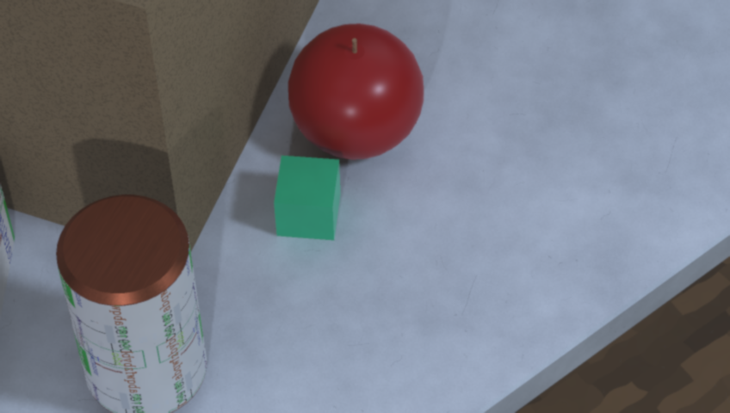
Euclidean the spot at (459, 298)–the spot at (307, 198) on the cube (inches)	4
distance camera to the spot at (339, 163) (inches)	47.6
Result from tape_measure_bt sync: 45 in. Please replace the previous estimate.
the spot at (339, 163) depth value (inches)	45
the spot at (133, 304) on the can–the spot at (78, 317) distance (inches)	1.5
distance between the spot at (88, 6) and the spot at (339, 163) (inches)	9.2
